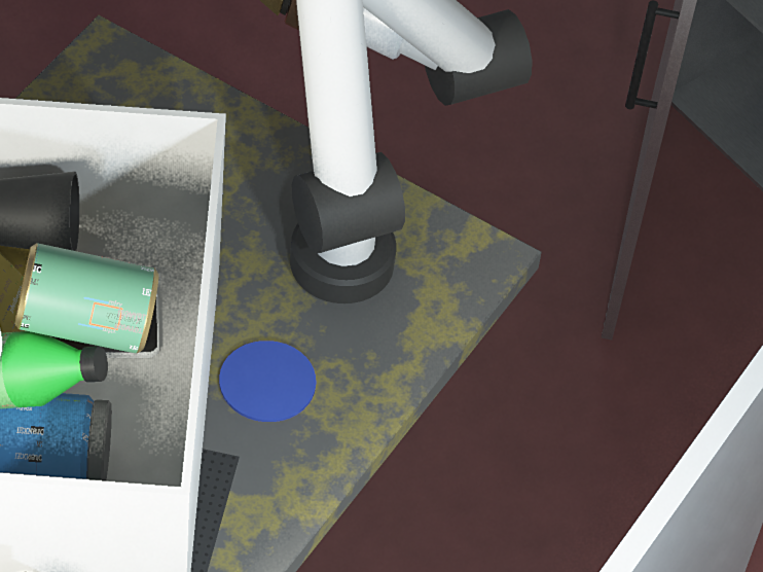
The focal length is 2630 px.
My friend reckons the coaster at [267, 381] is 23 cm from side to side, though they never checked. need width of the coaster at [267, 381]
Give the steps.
Depth ≈ 240.9 cm
Edge pixels: (219, 381), (315, 381)
Size in the image = 315 − 219 = 96 px
True size = depth × size in the image ÷ focal length = 240.9 × 96 ÷ 2630 = 8.8 cm
